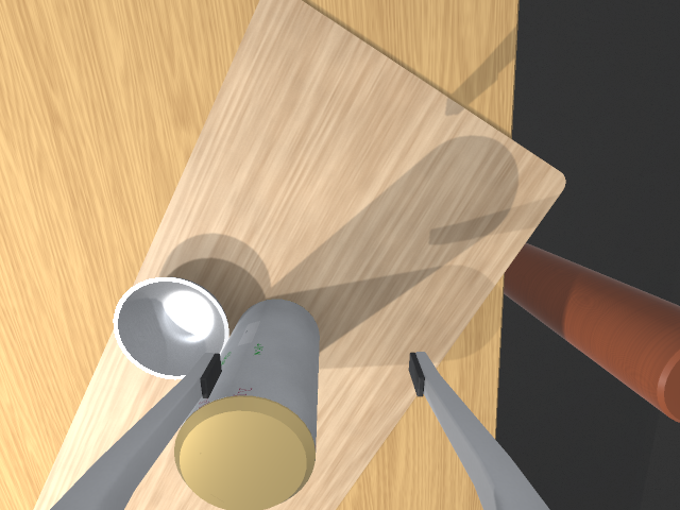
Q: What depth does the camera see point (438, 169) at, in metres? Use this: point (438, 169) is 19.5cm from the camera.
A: 0.195 m
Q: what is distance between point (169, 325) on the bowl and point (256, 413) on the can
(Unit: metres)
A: 0.118 m
